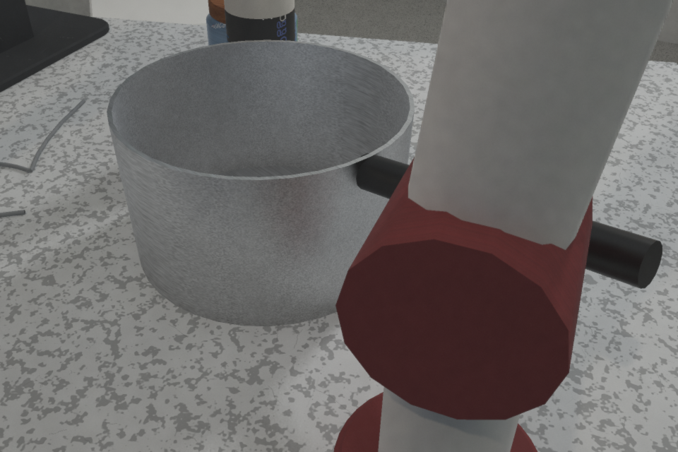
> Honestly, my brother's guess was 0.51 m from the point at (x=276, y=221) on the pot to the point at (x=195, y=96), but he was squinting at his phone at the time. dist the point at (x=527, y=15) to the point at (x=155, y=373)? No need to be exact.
Approximately 0.32 m
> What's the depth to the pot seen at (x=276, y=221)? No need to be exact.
Approximately 0.4 m
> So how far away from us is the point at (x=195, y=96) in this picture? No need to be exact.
Approximately 0.54 m
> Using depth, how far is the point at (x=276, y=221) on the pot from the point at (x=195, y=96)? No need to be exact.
Approximately 0.19 m
